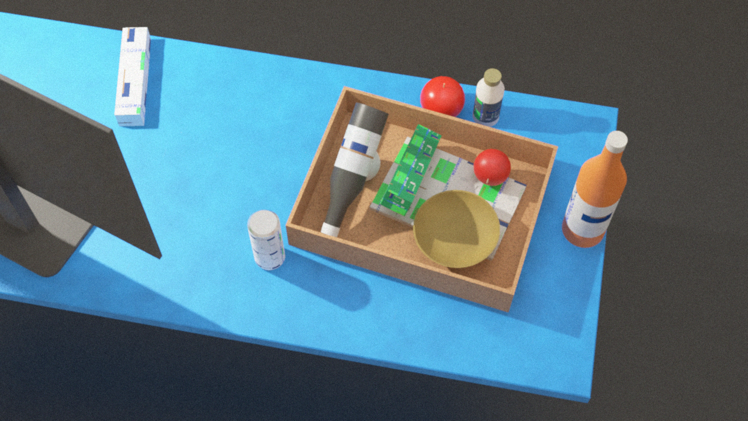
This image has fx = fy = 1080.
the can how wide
0.05 m
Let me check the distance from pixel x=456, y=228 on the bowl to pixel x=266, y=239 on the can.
0.34 m
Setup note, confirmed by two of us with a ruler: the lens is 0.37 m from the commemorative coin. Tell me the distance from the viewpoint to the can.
1.77 m
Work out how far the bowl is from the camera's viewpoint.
1.9 m
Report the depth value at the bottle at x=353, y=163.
1.85 m
